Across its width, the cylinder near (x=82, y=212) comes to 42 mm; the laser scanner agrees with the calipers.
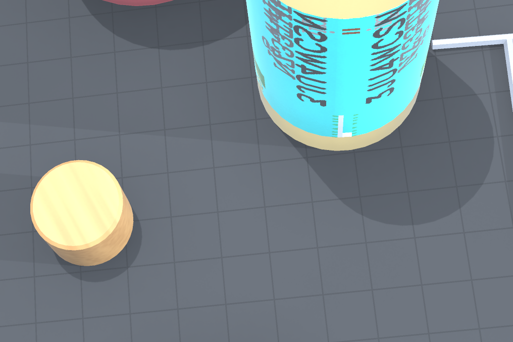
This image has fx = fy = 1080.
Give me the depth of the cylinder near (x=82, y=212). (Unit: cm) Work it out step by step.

Actual size = 4.2 cm (your figure)
Edges: (43, 239), (120, 187)
Size in pixels = √((120 - 43)² + (239 - 187)²) = 93 px
Depth = focal length × actual size / size in pixels = 1080 × 4.2 / 93 = 48.8 cm
